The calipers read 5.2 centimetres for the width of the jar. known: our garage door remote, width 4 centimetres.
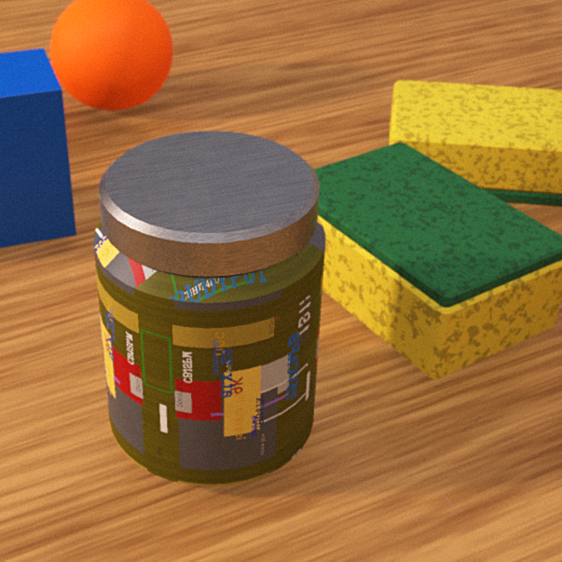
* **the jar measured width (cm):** 5.2
